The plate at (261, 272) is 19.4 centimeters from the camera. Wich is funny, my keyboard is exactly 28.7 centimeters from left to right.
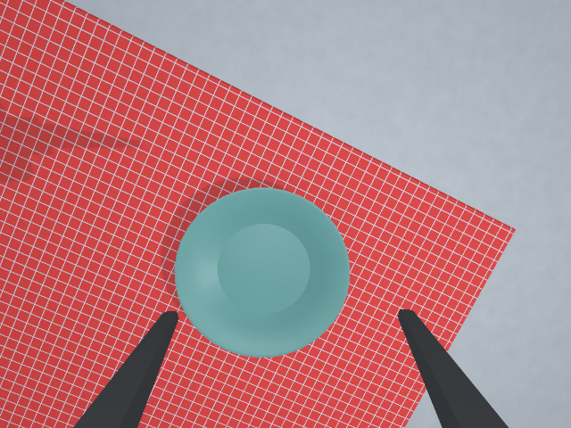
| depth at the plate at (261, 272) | 19.4 centimeters |
